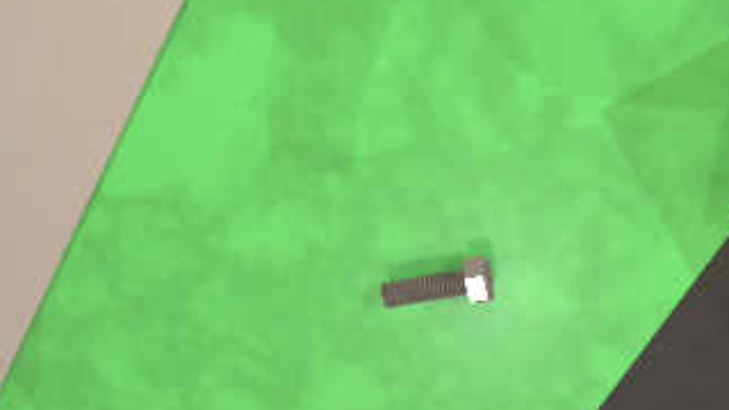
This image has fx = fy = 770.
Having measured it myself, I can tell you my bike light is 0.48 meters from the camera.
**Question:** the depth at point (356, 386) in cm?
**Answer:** Its depth is about 18.4 cm.

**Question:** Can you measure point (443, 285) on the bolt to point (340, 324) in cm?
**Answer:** I'd say 3 cm.

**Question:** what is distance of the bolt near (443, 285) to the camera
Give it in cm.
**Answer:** 16.3 cm, roughly.

